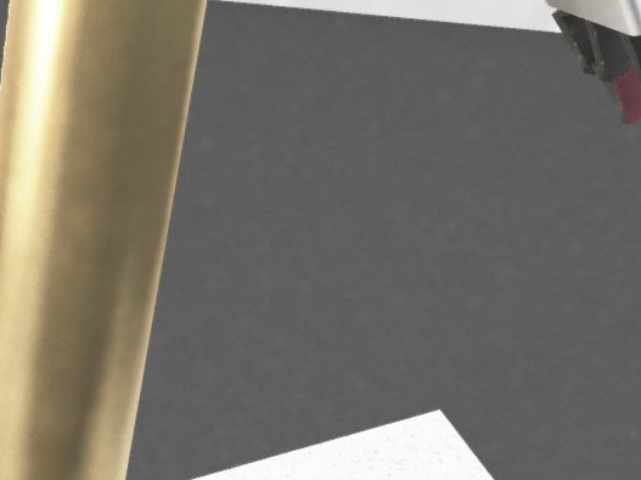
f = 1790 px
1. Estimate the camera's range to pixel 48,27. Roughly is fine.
70 centimetres
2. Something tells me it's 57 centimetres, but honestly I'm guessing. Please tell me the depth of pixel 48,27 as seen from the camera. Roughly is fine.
70 centimetres
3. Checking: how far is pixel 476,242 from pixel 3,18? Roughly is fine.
114 centimetres
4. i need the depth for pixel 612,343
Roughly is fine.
278 centimetres
